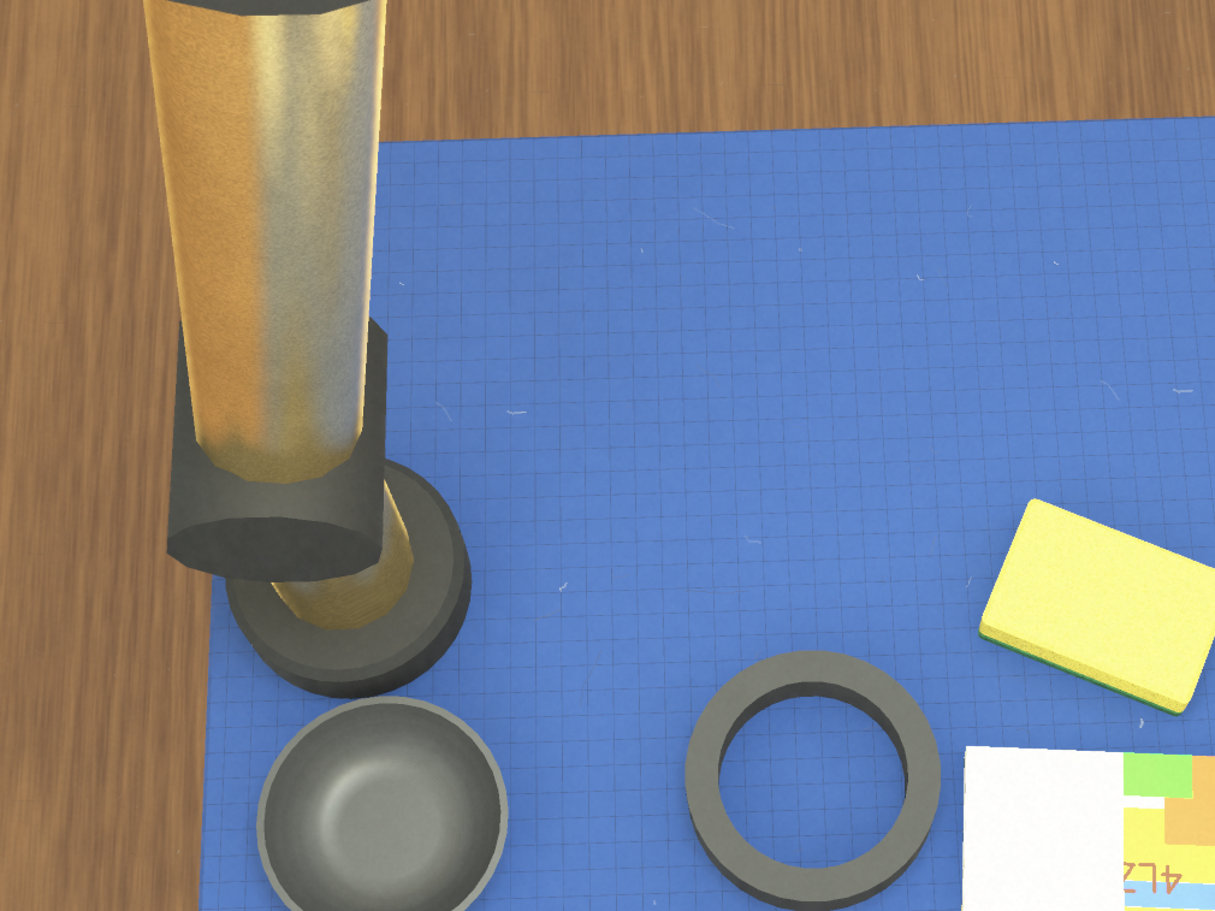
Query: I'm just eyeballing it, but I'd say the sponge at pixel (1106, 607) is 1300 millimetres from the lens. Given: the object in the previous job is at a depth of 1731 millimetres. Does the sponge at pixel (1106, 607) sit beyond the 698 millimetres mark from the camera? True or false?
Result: true
